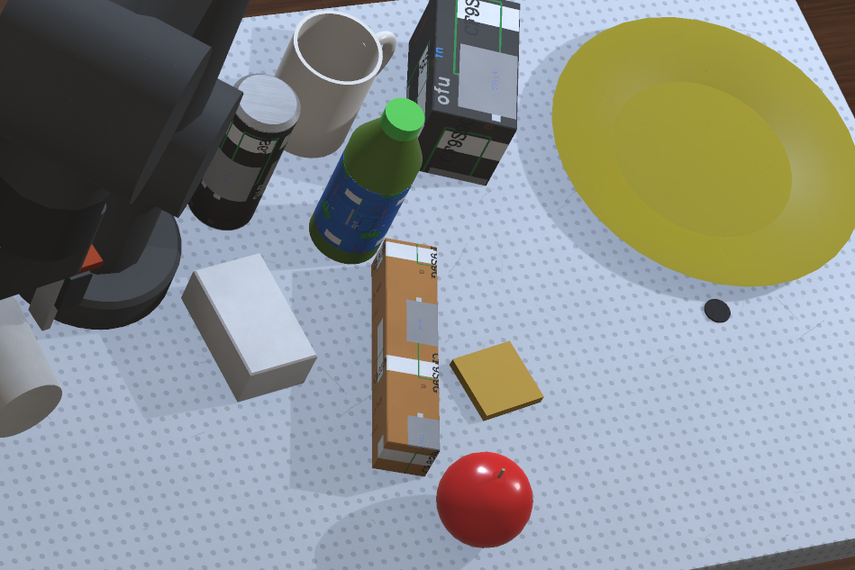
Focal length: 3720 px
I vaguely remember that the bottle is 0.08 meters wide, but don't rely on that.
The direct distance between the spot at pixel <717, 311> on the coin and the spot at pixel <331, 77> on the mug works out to 0.35 meters.
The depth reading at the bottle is 2.74 meters.
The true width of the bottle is 0.06 meters.
